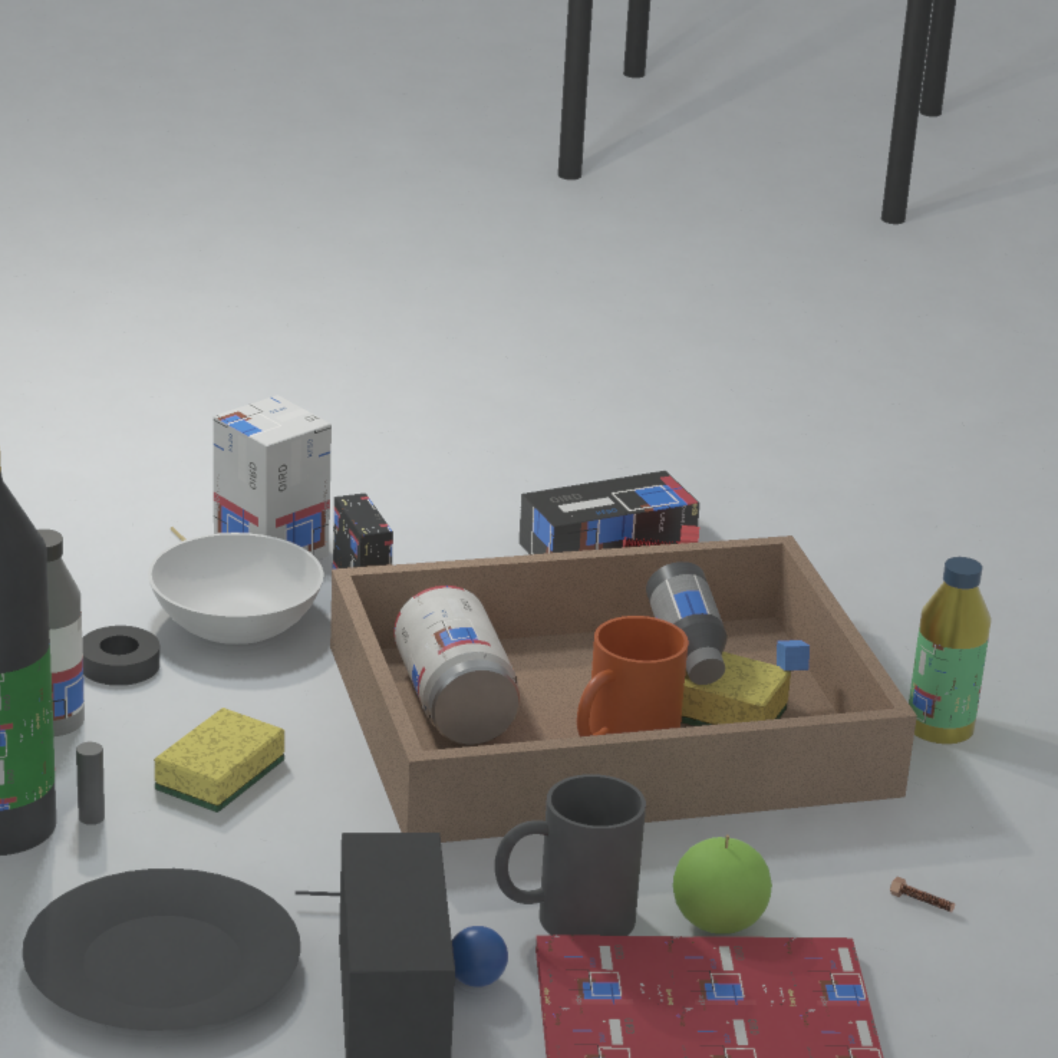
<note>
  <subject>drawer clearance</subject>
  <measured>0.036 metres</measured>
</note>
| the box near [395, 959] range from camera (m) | 1.9 |
